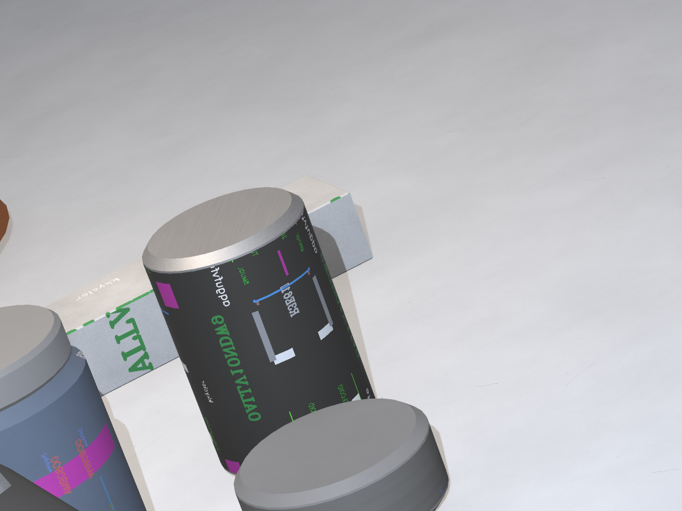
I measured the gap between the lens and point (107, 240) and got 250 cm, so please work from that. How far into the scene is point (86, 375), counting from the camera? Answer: roughly 176 cm
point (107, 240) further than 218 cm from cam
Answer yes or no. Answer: yes
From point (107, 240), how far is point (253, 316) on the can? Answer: roughly 56 cm
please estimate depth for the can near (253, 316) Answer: roughly 196 cm
